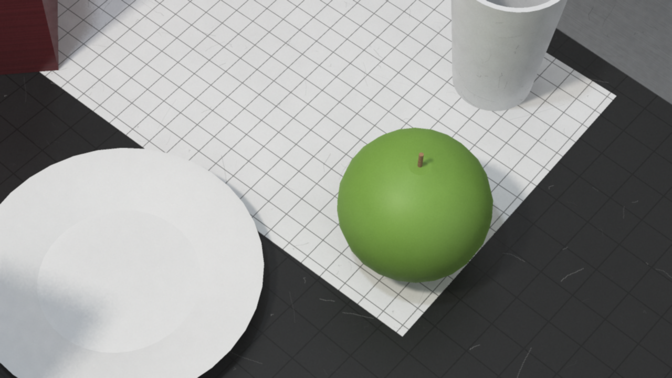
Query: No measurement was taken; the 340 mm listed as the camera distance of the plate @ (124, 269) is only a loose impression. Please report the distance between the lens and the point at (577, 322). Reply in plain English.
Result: It's 763 mm away.
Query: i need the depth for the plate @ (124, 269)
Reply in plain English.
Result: 770 mm from the camera.
